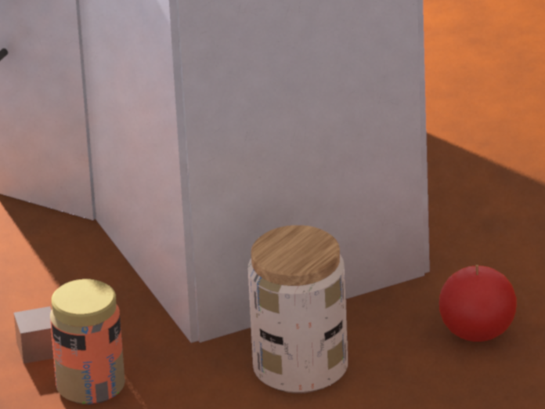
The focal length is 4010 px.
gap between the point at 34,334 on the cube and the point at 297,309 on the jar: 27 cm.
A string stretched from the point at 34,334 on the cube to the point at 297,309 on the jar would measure 27 cm.
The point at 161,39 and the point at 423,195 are 34 cm apart.
